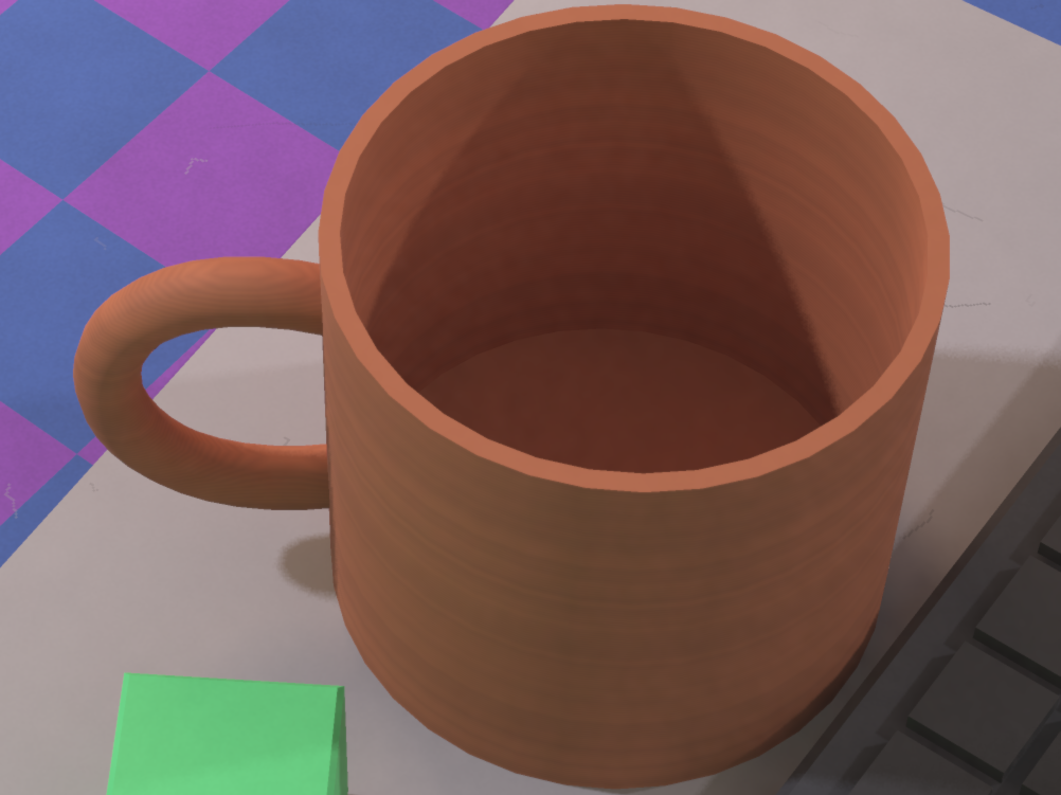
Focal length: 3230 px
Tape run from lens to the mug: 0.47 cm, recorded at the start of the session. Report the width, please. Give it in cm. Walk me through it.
0.47 cm can't be right, so I'll go by the picture.
Distance ≈ 46.8 cm
Edge pixels: (343, 145), (878, 610)
Size in pixels = √((878 − 343)² + (610 − 145)²) = 709 px
True size = distance × size in pixels / focal length = 46.8 × 709 / 3230 = 10.3 cm
